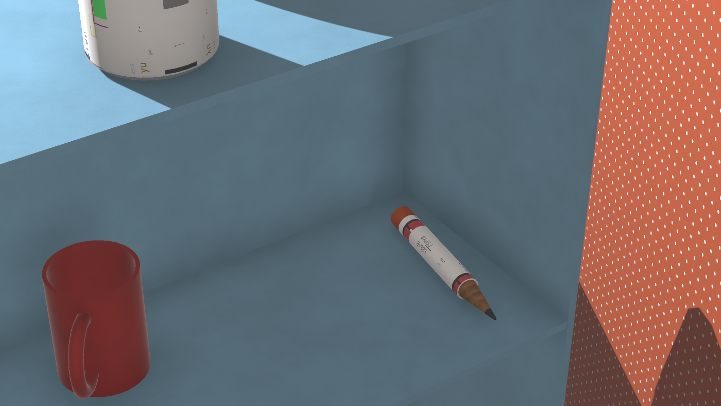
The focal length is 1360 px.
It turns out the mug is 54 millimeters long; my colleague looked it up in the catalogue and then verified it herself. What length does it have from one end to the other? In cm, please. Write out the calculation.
Actual span = 5.4 cm (given)
So the length is 5.4 cm.
